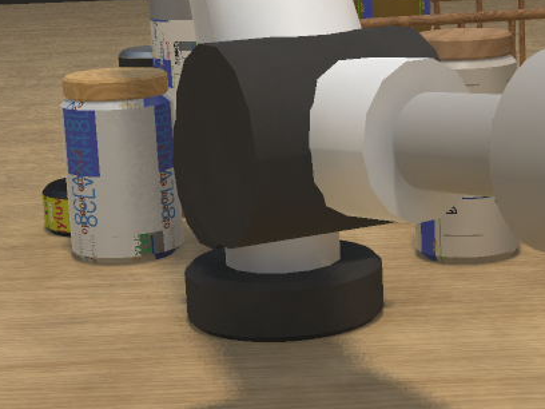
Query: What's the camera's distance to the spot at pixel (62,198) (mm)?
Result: around 1156 millimeters
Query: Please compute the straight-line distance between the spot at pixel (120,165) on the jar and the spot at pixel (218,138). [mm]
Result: around 398 millimeters
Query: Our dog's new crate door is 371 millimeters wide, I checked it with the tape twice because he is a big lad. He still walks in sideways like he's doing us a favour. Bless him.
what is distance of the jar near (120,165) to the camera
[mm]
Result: around 1052 millimeters
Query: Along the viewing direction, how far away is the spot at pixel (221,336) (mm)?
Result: around 880 millimeters
